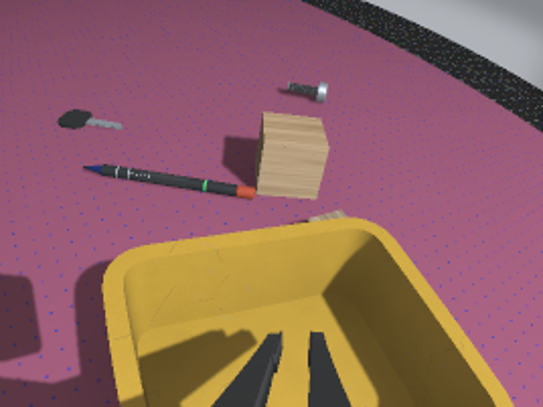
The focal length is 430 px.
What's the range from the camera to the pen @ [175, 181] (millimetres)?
250
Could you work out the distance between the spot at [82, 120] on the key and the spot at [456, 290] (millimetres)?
284
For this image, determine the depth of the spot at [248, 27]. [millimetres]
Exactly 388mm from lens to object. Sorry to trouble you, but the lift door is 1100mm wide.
388
